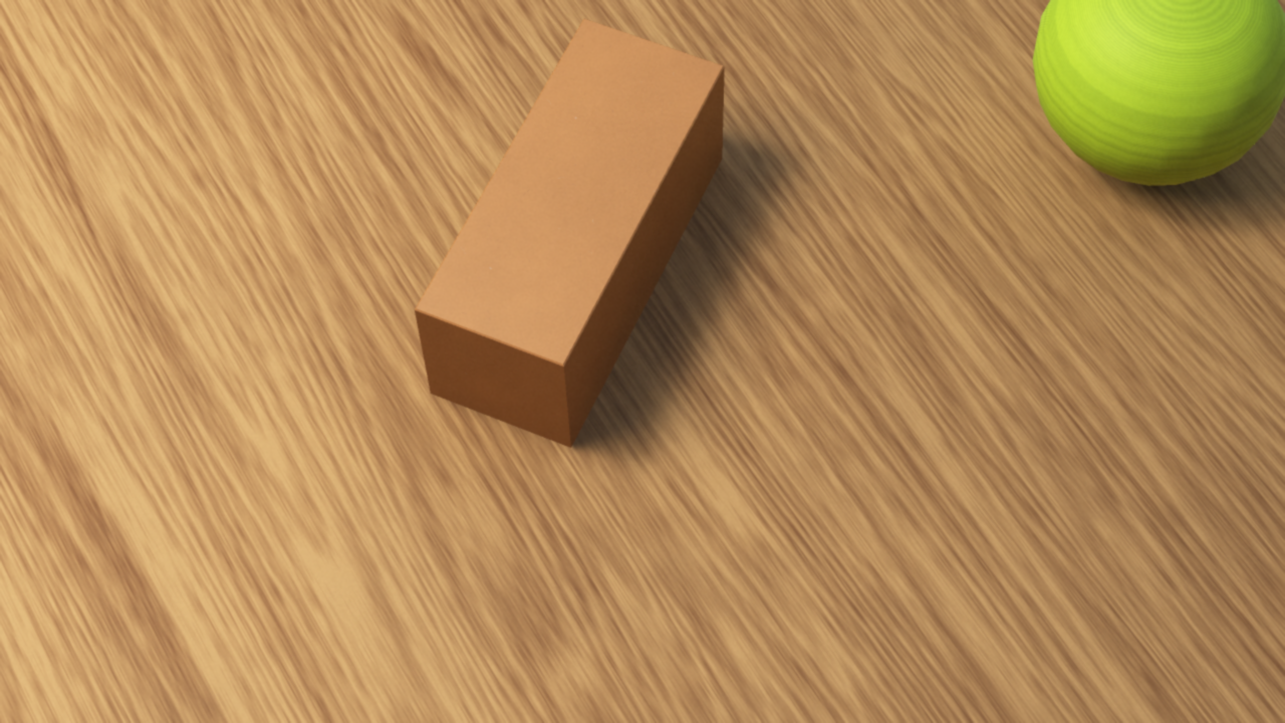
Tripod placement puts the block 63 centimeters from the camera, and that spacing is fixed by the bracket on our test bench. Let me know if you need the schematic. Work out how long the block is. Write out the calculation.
Depth = 63.0 cm (from the question)
Edge pixels: (475, 411), (666, 46)
Span in the image = sqrt((666 - 475)**2 + (411 - 46)**2) = 412 px
Focal length ~ 2270 px
Actual span = depth * span in the image / focal length = 63.0 * 412 / 2270 = 11.4 cm
